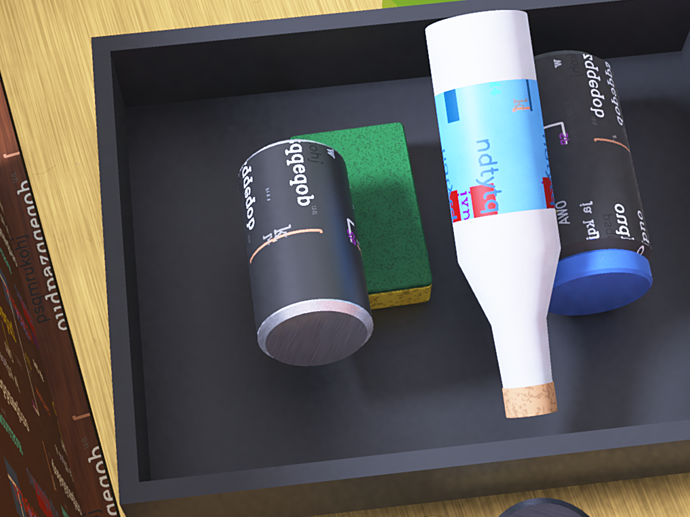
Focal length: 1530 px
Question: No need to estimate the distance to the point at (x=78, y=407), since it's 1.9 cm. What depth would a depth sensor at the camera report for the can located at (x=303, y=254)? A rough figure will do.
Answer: 0.86 m

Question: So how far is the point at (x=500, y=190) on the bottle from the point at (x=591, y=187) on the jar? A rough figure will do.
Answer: 0.08 m

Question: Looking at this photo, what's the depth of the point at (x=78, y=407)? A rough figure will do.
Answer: That 1.9 cm doesn't fit this picture. I'd estimate 1.89 m.

